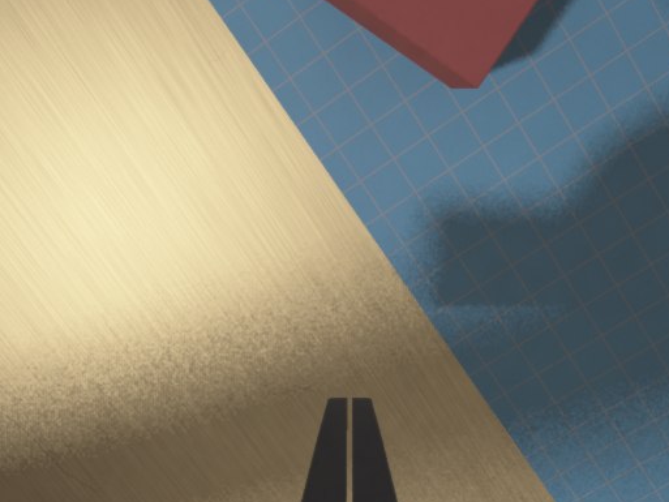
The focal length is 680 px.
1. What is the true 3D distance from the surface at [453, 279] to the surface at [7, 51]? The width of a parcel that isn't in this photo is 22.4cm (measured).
about 13.5cm
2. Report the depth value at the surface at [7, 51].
about 18.6cm
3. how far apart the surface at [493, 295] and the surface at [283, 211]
about 6.5cm
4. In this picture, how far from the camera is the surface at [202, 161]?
about 19cm
